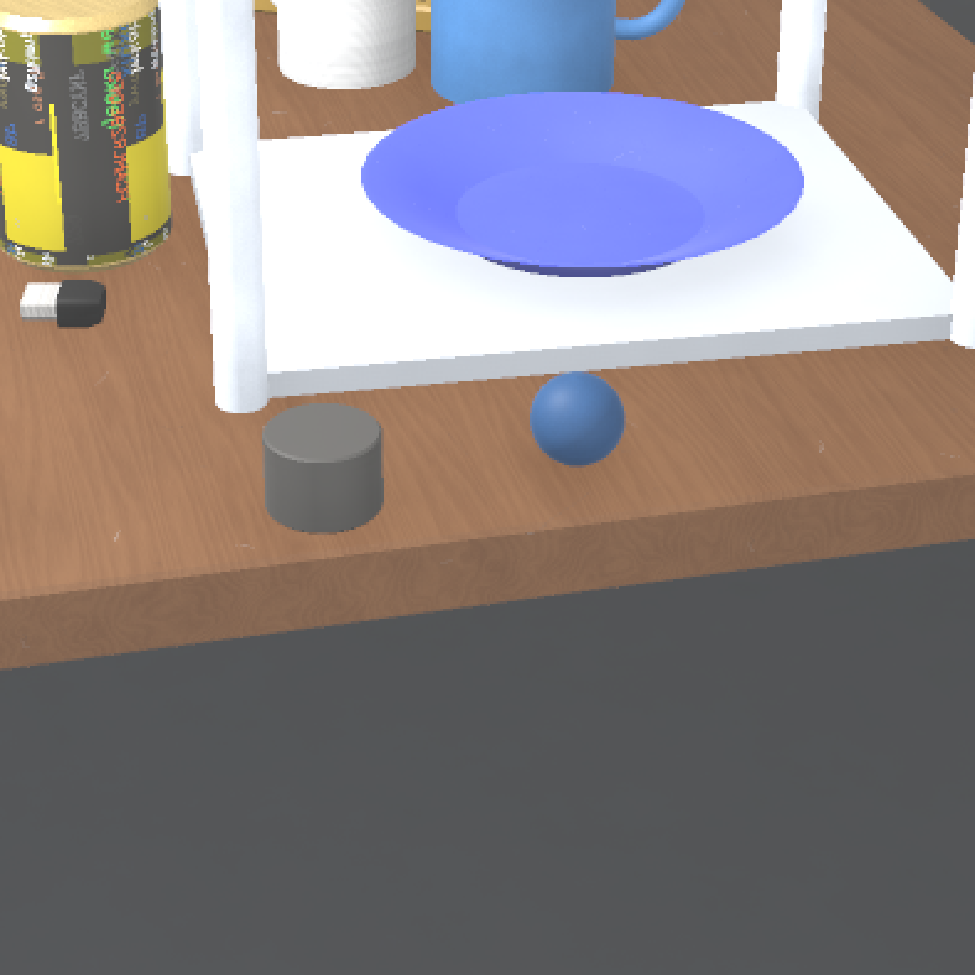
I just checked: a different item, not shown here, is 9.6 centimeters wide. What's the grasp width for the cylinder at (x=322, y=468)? roughly 3.9 centimeters
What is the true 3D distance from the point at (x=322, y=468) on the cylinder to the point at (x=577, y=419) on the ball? roughly 9.3 centimeters
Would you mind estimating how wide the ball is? roughly 3.1 centimeters
